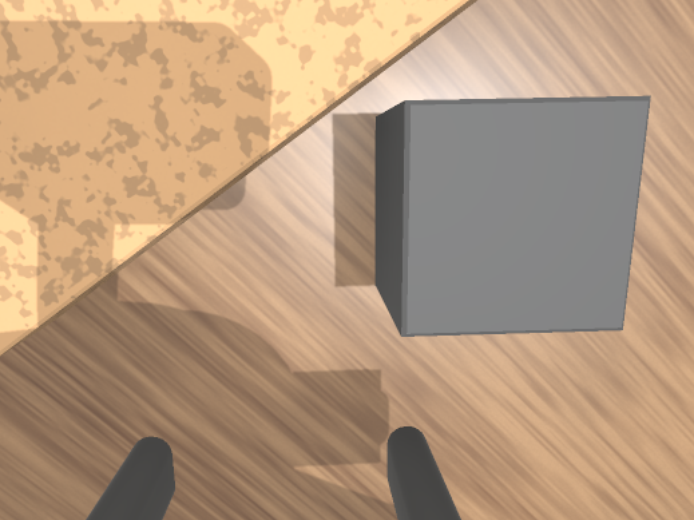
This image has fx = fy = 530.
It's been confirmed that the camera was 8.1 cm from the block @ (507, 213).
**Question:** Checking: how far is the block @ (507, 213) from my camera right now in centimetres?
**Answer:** 8.1

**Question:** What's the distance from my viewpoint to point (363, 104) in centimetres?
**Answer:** 11.1

